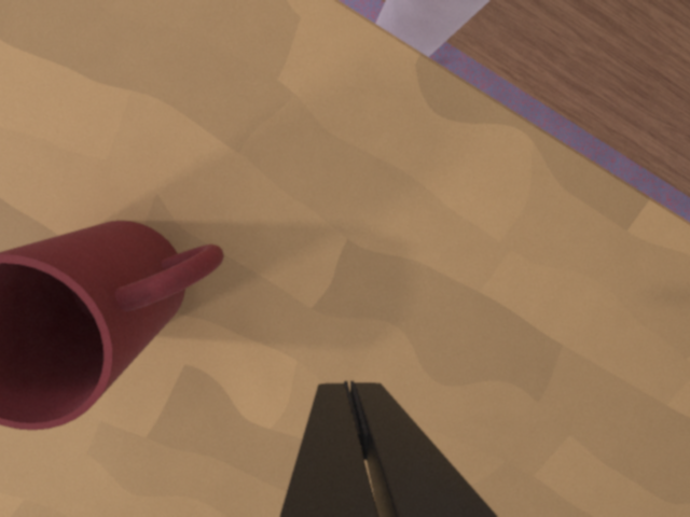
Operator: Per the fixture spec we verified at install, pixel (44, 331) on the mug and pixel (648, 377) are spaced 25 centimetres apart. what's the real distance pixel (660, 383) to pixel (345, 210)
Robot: Approx. 16 centimetres.
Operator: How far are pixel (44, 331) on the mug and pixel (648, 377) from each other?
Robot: 25 centimetres.
